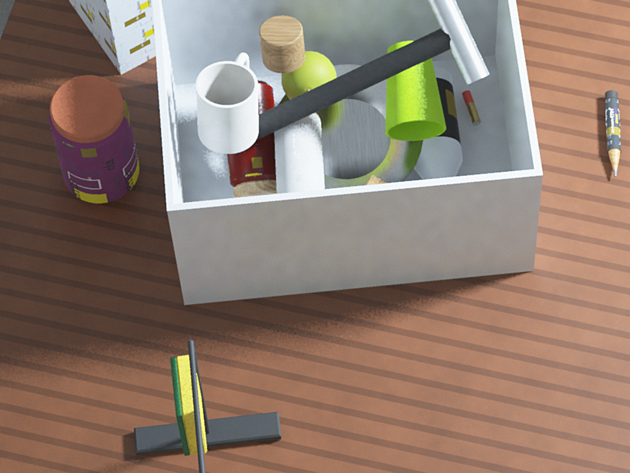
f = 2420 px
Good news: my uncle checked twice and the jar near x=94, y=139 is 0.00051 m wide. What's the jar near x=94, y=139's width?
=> Roughly 0.09 m. The 0.00051 m figure must have the wrong number or unit.
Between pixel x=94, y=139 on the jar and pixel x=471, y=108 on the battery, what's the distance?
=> ~0.46 m
